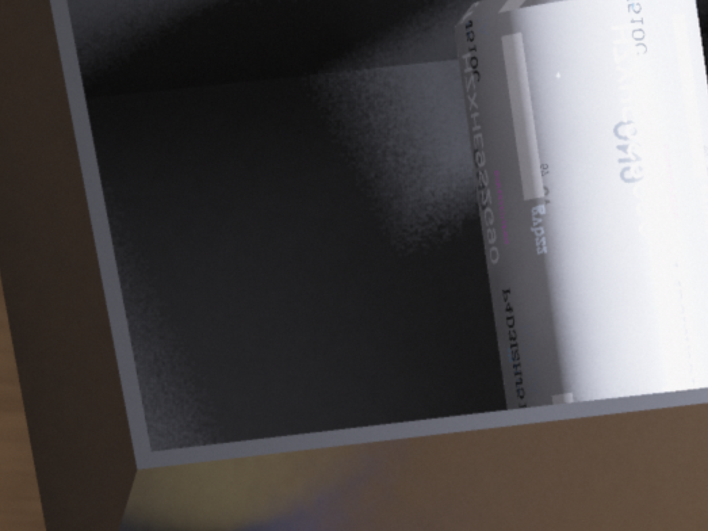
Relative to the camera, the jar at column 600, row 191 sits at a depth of 1.9m.
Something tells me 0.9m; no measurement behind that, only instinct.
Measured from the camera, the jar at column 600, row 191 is 1.9m away.
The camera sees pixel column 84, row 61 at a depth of 2m.
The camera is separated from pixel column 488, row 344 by 2.1m.
